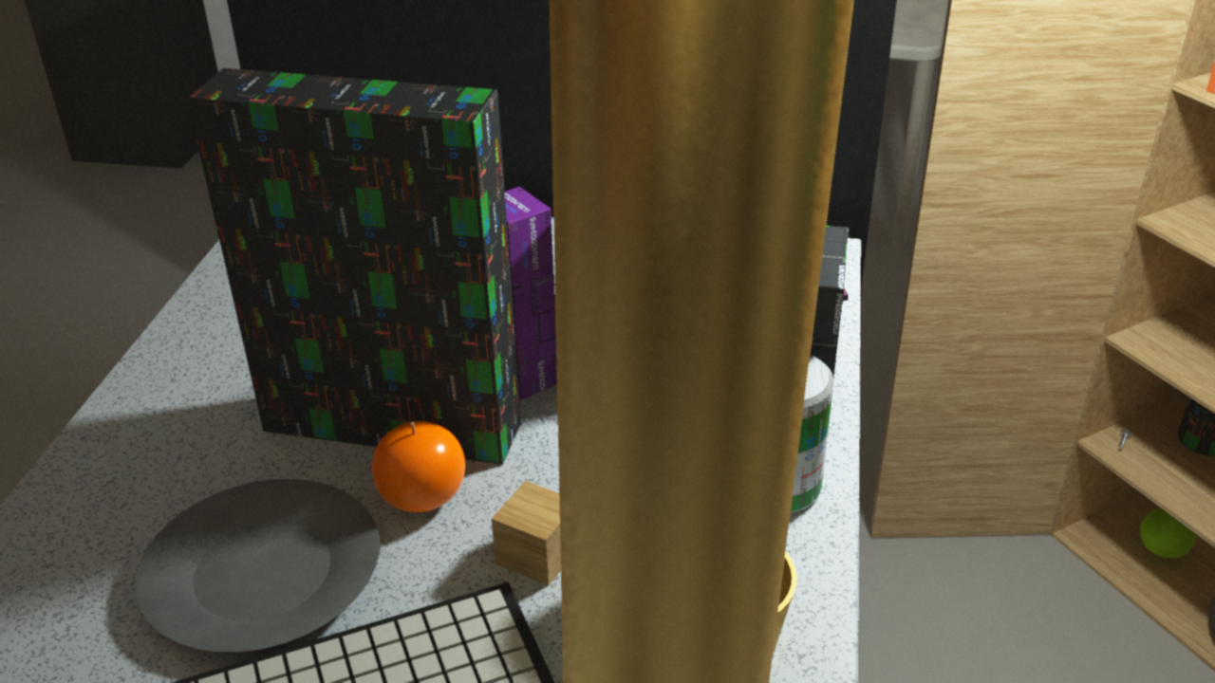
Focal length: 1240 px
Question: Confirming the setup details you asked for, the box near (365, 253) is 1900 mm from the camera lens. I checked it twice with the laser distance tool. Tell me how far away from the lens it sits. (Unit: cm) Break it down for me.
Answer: Distance = 190.0 cm (your figure)
Answer: 190.0 cm
